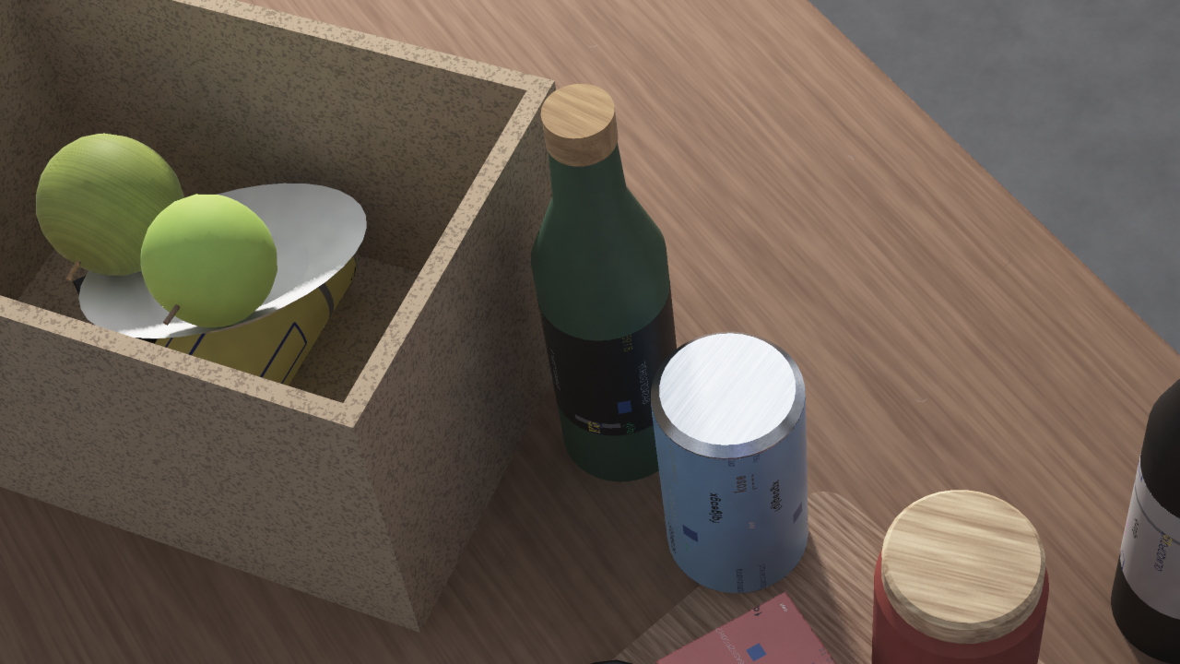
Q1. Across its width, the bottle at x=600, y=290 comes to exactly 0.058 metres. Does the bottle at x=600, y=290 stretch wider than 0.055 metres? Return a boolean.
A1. True

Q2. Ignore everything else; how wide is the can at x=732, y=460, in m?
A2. 0.064

